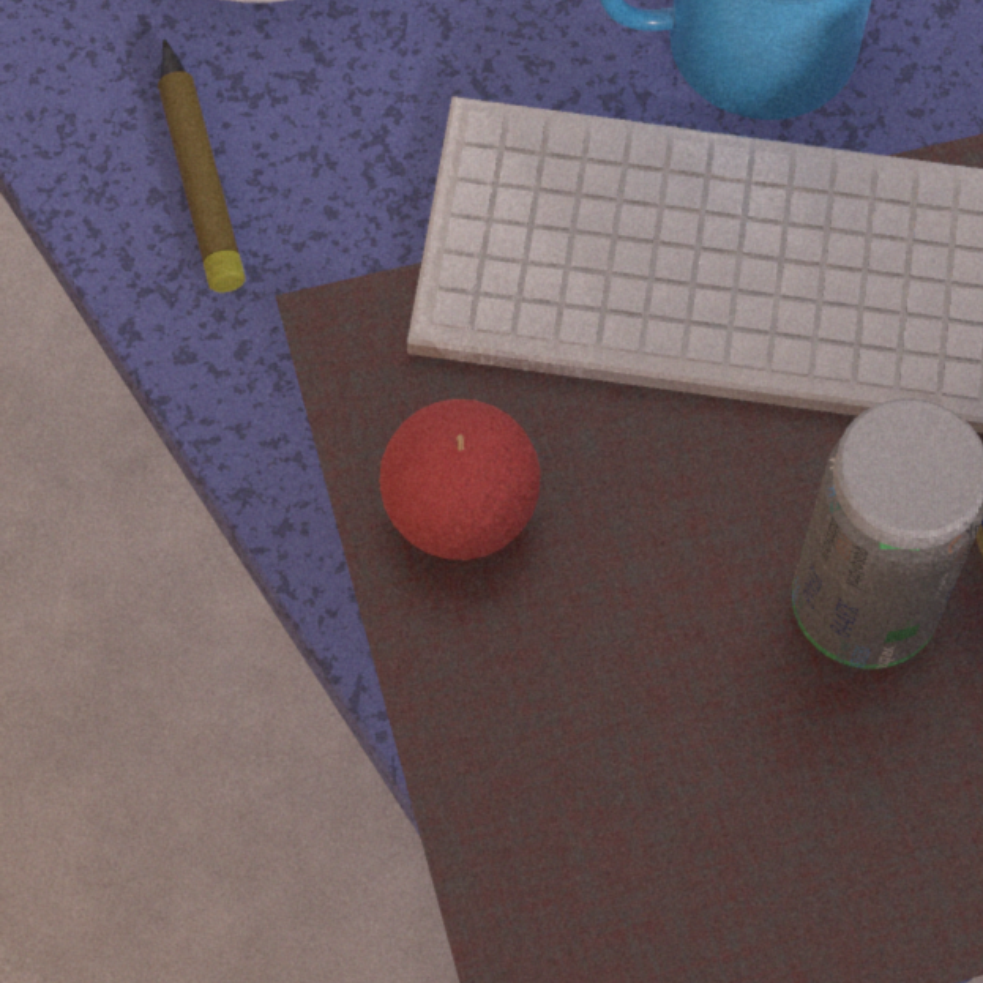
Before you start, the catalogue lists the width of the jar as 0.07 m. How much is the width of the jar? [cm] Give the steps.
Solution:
Actual size ≈ 7.0 cm, as given
No estimate is needed, so the answer is 7.0 cm.
